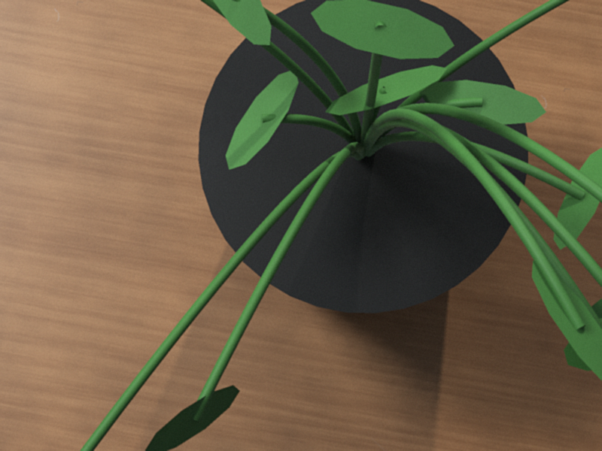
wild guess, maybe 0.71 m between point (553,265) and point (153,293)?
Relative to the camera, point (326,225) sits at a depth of 0.93 m.
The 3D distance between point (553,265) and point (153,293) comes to 0.42 m.
